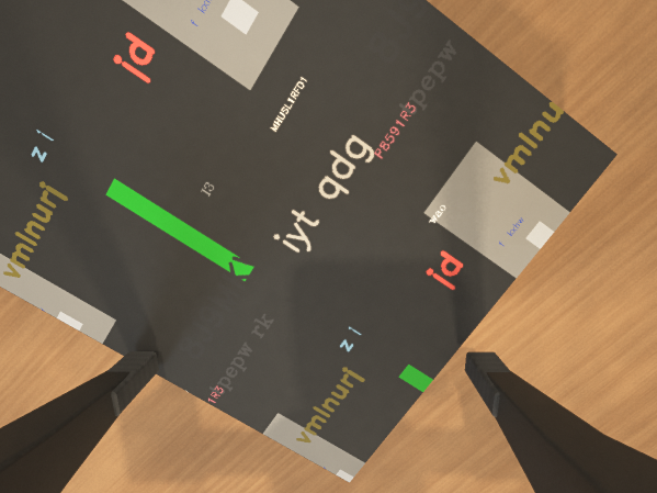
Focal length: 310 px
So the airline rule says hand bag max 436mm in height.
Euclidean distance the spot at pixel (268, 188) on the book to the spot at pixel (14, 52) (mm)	83
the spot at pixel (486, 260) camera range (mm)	104
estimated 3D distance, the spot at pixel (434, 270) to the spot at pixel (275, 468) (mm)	119
